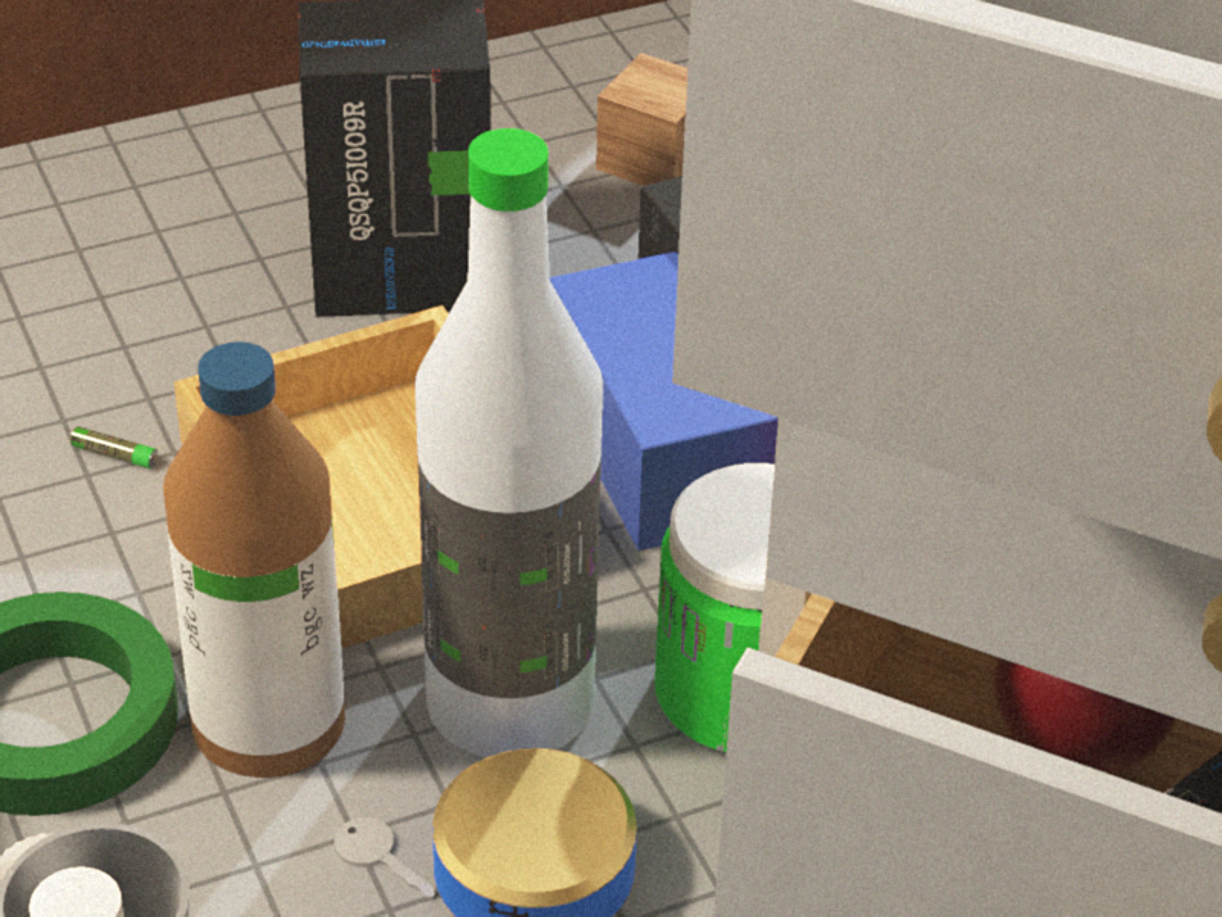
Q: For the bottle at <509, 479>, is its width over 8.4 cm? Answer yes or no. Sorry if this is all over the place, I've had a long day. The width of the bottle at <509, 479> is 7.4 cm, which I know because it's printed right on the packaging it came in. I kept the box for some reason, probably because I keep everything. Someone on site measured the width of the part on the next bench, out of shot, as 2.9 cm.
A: No.
